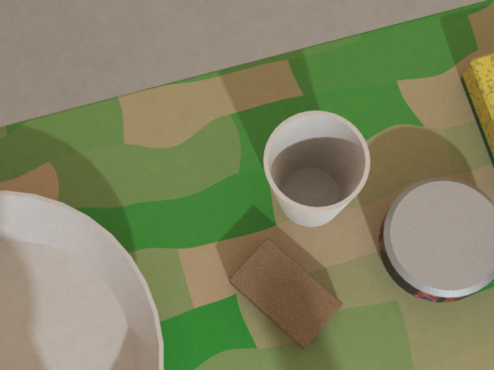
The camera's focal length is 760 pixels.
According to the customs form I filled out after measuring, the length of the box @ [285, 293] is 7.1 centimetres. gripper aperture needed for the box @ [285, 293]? 4.2 centimetres
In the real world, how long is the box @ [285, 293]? 7.1 centimetres
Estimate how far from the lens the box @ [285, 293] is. 53.1 centimetres
